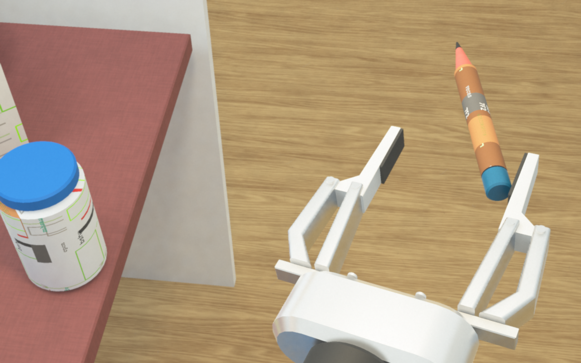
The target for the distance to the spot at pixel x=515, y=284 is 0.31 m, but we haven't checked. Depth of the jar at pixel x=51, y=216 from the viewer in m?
0.67 m.
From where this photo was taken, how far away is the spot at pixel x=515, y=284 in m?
1.53 m.
